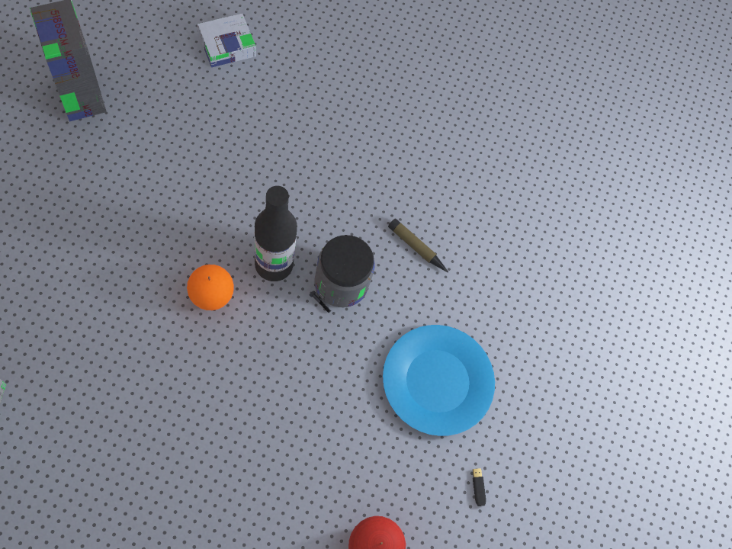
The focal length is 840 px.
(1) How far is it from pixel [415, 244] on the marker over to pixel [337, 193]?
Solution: Around 156 mm.
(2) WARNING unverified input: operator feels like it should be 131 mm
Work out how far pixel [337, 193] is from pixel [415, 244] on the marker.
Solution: Around 156 mm.
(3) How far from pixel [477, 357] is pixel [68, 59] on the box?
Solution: Around 750 mm.
